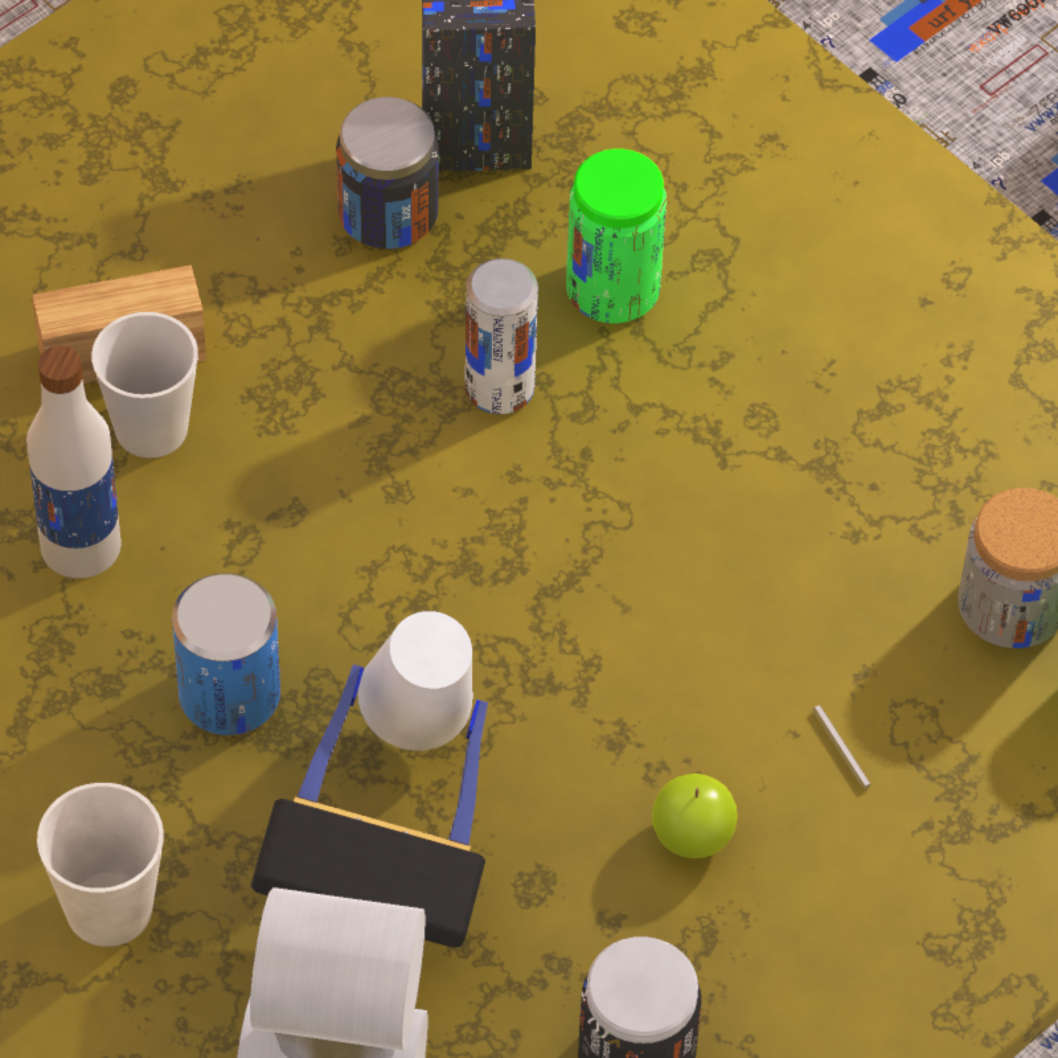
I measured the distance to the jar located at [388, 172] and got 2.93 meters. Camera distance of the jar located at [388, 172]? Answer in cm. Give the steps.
Depth = 293.0 cm (as stated)
No estimate is needed, so the answer is 293.0 cm.
